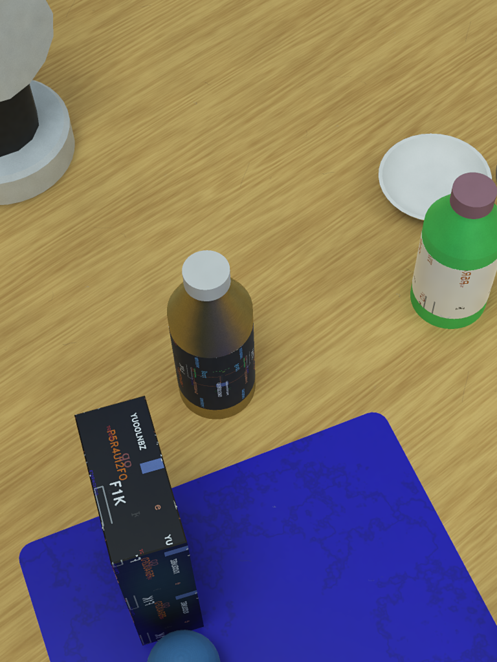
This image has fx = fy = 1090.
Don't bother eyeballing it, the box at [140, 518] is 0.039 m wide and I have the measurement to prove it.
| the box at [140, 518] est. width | 0.039 m. |
